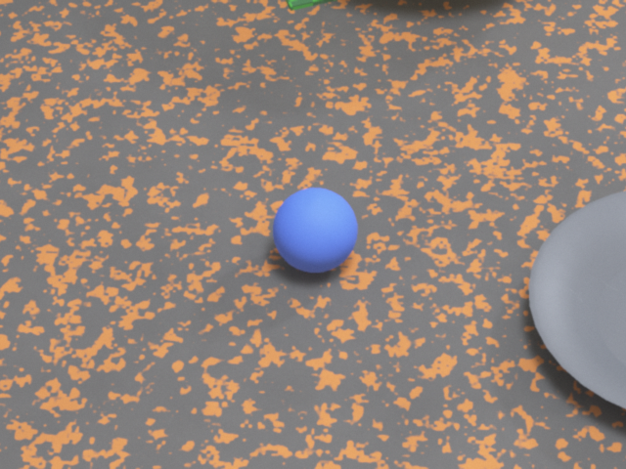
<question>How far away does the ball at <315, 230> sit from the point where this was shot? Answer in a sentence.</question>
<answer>The ball at <315, 230> is at a depth of 86 cm.</answer>
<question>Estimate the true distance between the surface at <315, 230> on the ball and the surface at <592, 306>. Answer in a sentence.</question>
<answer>The segment joining the surface at <315, 230> on the ball and the surface at <592, 306> has a length of 13 cm.</answer>
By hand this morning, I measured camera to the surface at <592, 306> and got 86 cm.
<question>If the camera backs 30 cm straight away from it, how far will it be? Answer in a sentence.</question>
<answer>That would be 116 cm.</answer>
